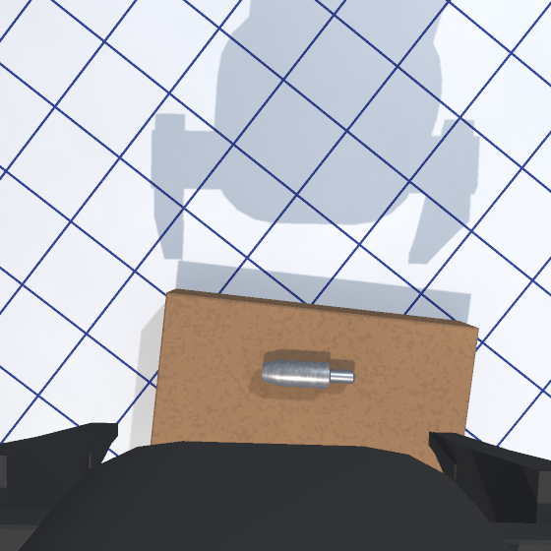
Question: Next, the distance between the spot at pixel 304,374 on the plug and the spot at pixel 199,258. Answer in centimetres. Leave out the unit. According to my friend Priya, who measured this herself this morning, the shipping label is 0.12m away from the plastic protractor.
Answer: 7.5

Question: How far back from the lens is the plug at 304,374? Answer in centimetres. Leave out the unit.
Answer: 20.5

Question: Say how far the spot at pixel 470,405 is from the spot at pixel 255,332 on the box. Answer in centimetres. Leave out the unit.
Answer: 11.2

